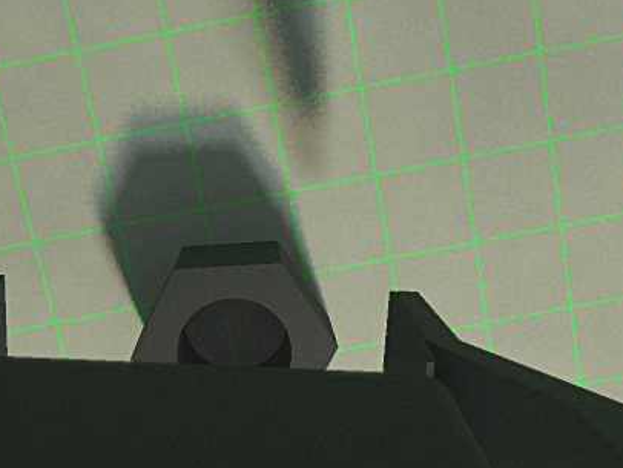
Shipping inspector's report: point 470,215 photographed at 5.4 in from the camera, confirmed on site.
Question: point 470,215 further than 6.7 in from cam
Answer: no

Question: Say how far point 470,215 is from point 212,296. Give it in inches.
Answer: about 1.9 in

